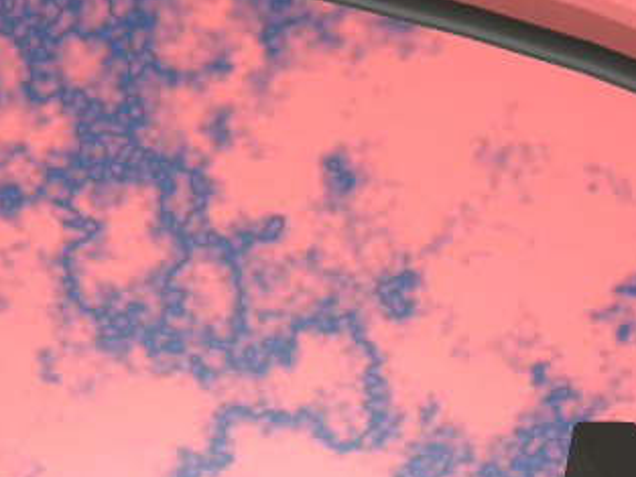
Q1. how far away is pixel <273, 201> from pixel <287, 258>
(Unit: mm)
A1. 12 mm

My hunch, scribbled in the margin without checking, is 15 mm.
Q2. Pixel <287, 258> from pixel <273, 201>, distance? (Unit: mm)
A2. 12 mm

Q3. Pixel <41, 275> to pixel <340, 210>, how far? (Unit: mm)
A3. 61 mm

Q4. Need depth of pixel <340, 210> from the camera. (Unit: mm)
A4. 187 mm

